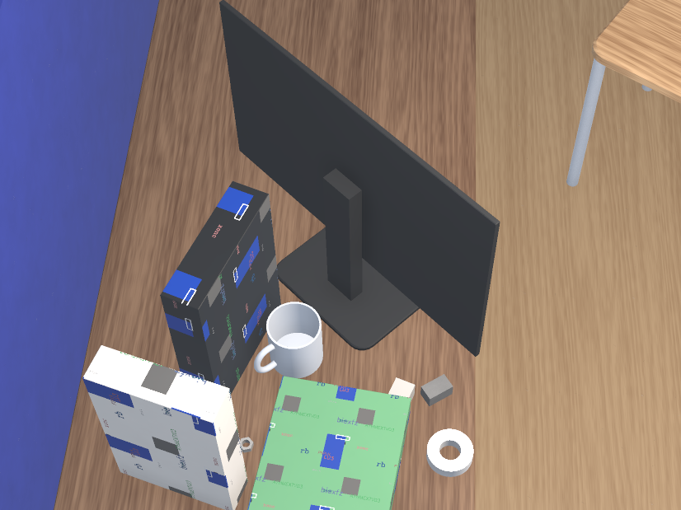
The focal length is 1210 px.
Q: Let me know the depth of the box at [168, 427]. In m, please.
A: 1.57
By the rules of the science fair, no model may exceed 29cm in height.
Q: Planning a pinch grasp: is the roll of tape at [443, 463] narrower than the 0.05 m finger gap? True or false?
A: False
